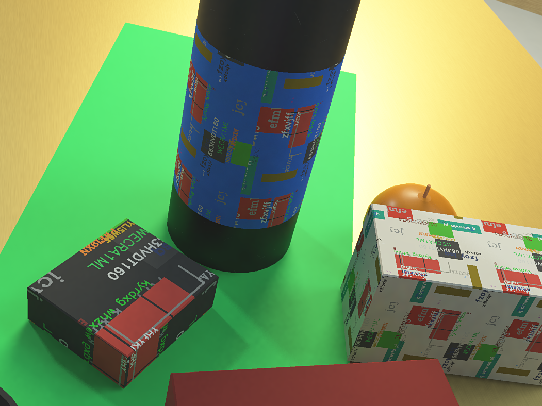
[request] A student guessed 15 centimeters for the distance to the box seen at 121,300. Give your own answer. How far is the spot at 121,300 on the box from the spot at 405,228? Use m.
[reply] About 0.17 metres.
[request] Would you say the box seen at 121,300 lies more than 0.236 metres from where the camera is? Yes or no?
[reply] Yes.
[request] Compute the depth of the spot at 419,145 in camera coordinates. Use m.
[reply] About 0.678 metres.
